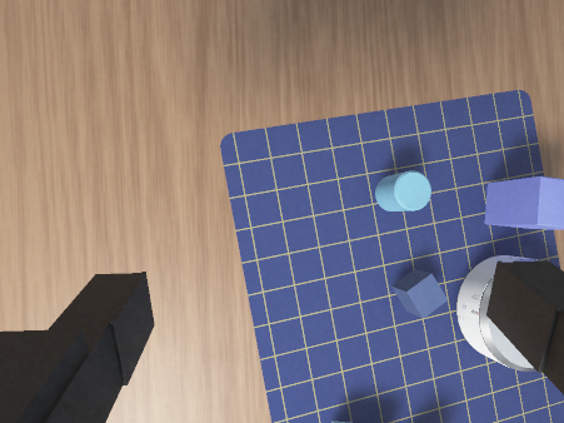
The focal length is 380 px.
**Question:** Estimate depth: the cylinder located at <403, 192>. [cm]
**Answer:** About 26.8 cm

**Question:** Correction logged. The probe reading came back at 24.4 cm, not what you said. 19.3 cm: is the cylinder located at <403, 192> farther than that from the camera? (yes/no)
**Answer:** Yes

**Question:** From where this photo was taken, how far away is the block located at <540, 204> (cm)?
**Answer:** About 24.2 cm

